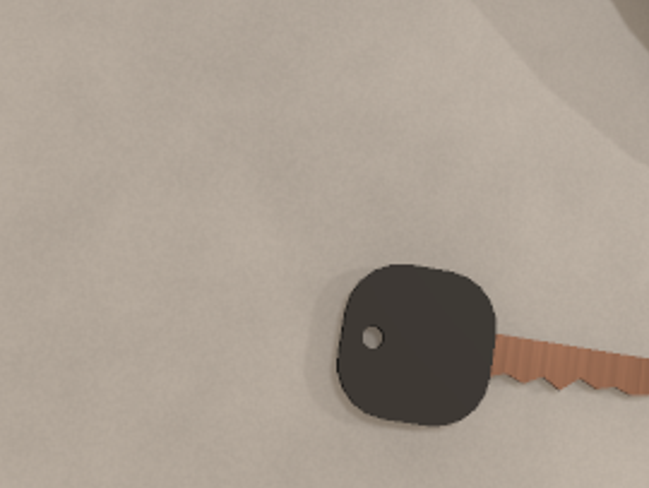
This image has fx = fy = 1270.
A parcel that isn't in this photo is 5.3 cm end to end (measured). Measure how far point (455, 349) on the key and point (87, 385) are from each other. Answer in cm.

~6.3 cm

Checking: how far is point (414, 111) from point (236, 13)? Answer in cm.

The distance is about 3.7 cm.

